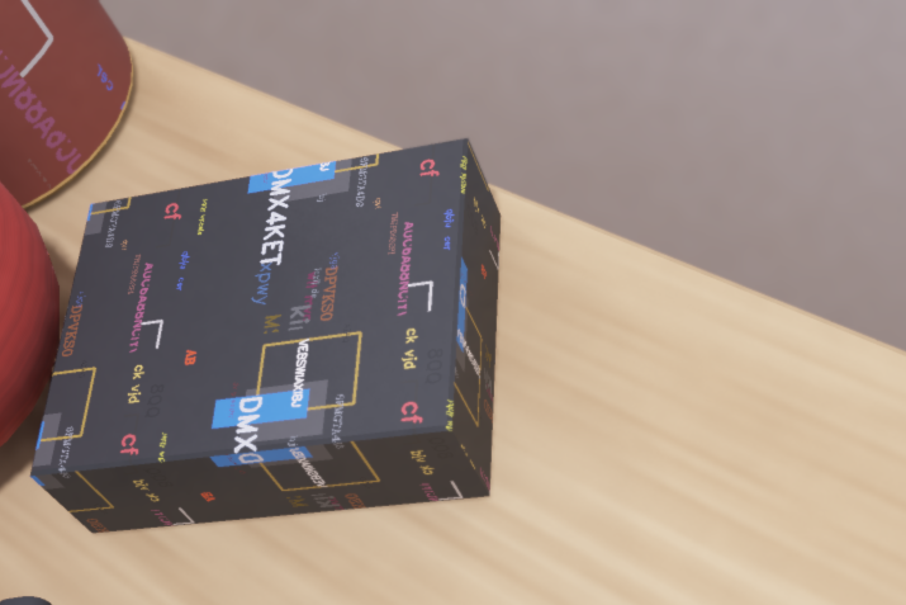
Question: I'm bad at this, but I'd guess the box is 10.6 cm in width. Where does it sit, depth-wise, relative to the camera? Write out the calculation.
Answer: Real span ≈ 9.3 cm
Edge pixels: (56, 356), (495, 315)
Apparent span = √((495 - 56)² + (356 - 315)²) = 441 px
Focal length ≈ 1470 px
Distance from the camera = focal length × real span / apparent span = 1470 × 9.3 / 441 = 31.0 cm
